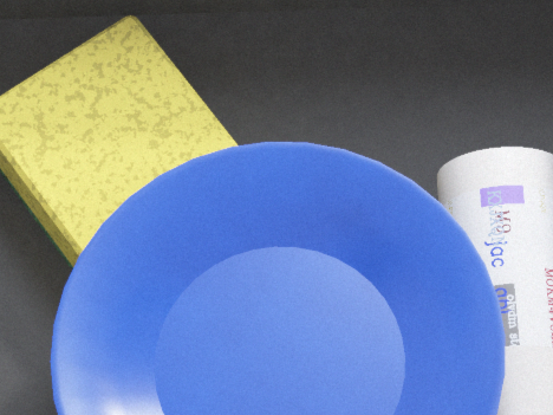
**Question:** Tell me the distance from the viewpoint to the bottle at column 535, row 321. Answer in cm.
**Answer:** 80.8 centimeters

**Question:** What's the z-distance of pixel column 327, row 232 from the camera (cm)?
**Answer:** 82 centimeters

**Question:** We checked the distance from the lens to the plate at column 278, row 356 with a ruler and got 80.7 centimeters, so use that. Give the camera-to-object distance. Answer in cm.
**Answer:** 80.7 centimeters

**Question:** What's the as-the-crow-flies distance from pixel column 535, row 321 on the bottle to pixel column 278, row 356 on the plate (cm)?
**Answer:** 9.1 centimeters

